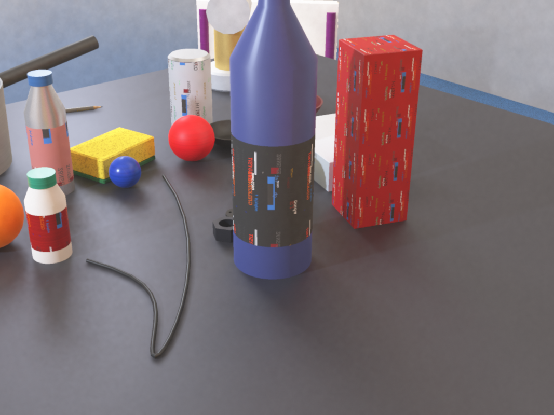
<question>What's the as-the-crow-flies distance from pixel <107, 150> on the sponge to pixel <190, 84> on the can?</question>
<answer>Around 18.8 cm</answer>
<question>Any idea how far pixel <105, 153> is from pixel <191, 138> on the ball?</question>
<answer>Around 12 cm</answer>
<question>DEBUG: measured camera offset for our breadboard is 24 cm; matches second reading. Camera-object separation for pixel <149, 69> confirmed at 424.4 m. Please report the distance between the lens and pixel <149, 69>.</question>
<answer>It looks closer to 424.4 cm, so I'd double-check that 424.4 m.</answer>
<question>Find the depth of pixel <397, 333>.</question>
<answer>Around 74.6 cm</answer>
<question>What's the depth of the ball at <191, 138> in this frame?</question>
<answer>Around 107.8 cm</answer>
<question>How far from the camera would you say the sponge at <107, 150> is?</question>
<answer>Around 106.2 cm</answer>
